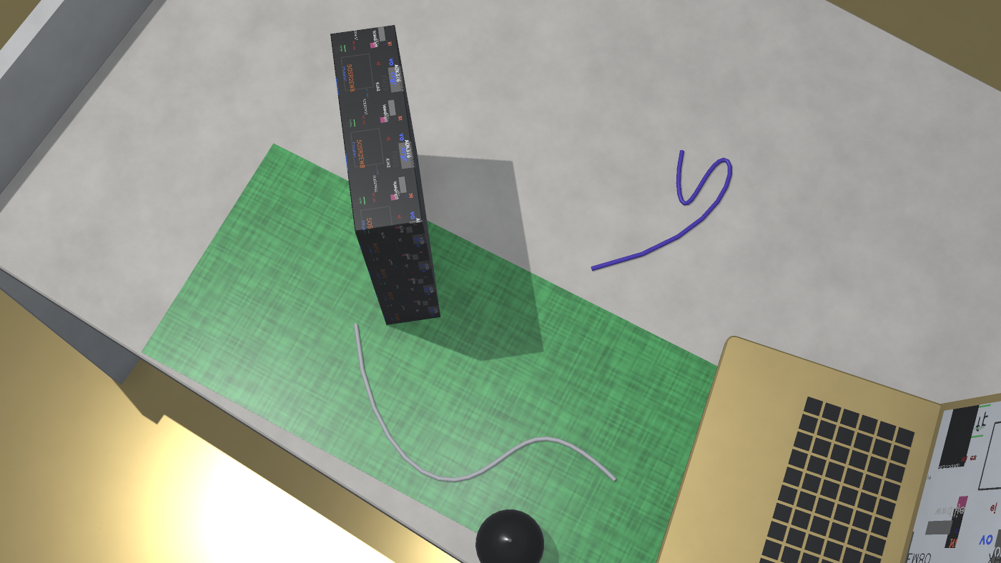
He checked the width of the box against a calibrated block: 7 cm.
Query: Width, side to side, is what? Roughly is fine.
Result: 7 cm
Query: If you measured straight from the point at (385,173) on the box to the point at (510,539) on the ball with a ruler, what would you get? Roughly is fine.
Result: 44 cm
